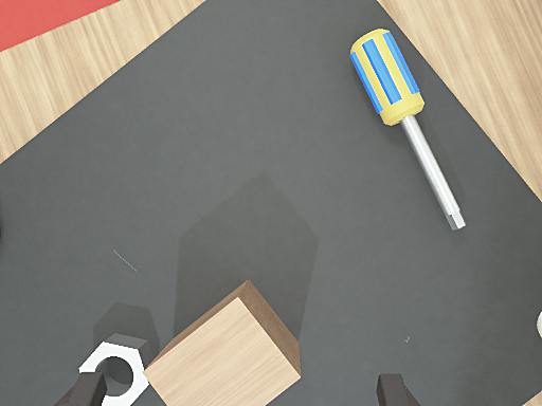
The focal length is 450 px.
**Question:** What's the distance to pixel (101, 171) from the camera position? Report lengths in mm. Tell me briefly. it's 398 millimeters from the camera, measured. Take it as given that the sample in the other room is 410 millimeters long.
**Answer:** It's 398 millimeters, as stated.

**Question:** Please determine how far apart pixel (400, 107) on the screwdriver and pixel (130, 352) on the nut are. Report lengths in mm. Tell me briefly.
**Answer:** Straight line: 294 millimeters.

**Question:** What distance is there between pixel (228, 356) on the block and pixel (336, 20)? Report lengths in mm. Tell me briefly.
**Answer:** 292 millimeters

